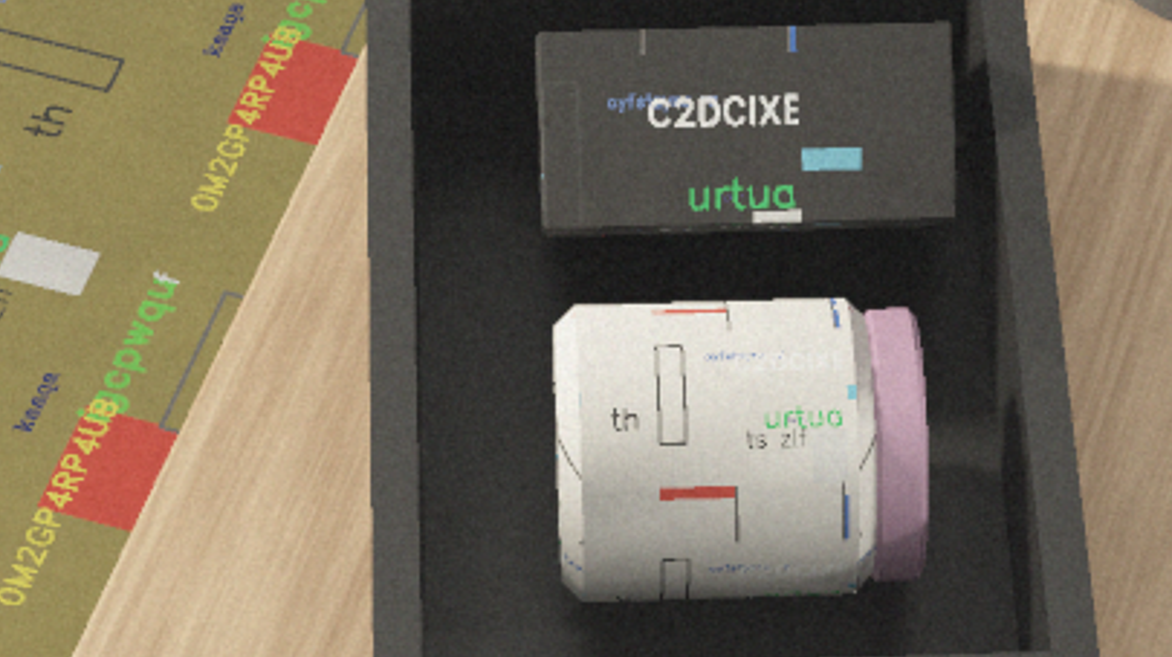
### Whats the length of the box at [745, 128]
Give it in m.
0.12 m.

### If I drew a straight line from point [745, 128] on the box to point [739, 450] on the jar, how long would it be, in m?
0.12 m.

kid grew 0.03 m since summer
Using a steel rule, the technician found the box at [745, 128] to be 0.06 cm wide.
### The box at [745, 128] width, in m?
Roughly 0.06 m. The 0.06 cm figure must have the wrong number or unit.

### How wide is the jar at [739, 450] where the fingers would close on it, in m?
0.1 m.

